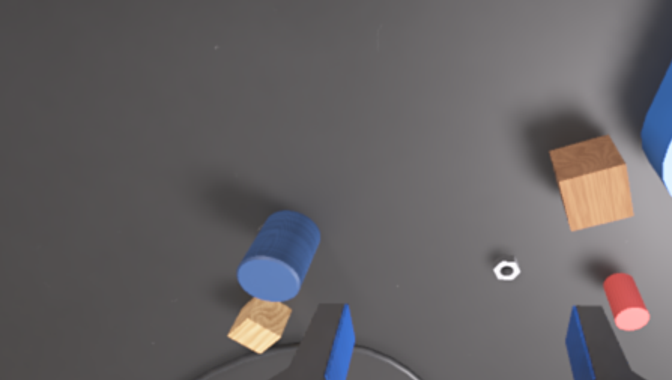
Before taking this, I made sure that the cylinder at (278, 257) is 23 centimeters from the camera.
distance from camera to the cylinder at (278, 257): 23 centimeters
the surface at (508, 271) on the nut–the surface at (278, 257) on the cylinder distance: 12.6 centimeters
